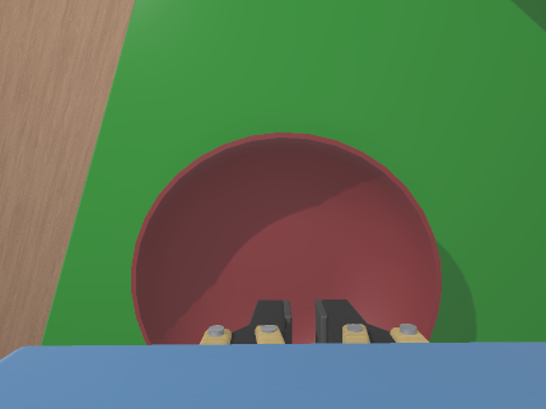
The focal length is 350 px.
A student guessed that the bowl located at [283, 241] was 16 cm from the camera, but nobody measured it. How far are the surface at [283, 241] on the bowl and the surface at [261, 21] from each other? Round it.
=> It's about 15 cm.
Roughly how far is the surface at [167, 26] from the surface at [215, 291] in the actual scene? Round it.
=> That's roughly 19 cm.
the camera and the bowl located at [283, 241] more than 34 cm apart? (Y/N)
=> N
